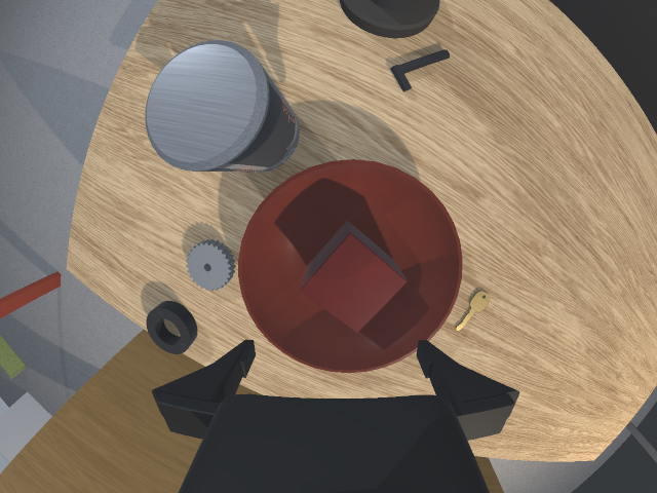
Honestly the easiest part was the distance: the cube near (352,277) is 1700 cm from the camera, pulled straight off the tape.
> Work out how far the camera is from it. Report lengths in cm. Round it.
1700 cm can't be right. It looks like about 19 cm.
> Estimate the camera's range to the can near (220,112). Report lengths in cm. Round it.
11 cm
